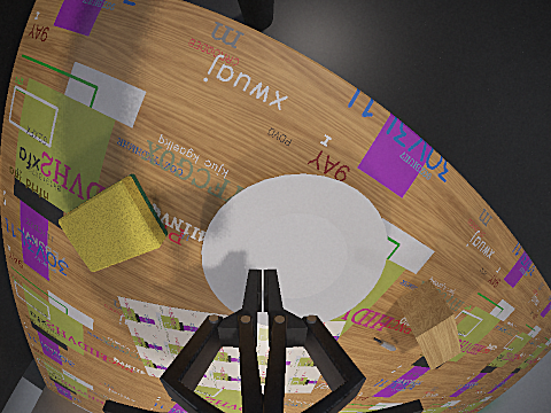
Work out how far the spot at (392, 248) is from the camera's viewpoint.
about 259 mm

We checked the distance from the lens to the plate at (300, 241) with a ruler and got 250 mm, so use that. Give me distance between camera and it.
250 mm

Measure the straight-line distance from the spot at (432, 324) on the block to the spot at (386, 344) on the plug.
about 113 mm

